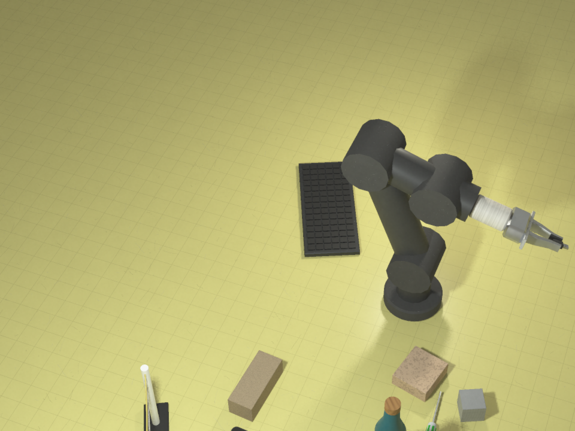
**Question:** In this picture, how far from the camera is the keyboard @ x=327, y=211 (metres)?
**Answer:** roughly 2.59m

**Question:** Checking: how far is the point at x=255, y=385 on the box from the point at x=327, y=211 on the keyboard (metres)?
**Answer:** roughly 0.54m

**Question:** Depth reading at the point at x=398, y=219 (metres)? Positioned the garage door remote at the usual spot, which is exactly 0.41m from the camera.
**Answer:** roughly 2.2m

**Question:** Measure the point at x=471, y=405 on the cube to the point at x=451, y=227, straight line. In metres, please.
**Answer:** roughly 0.53m

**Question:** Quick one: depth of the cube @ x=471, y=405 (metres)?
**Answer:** roughly 2.18m

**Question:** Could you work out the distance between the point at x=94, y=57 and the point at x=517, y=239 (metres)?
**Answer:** roughly 1.46m

